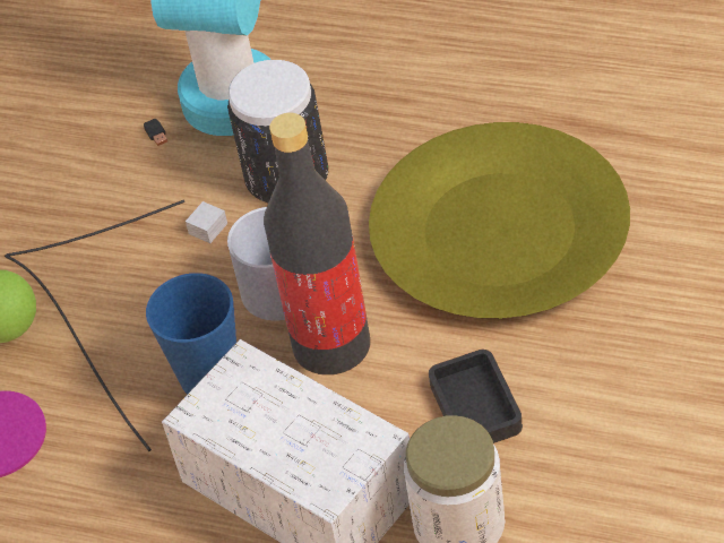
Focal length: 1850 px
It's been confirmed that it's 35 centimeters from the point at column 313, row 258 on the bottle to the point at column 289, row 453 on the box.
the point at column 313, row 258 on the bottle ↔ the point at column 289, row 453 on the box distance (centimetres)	35
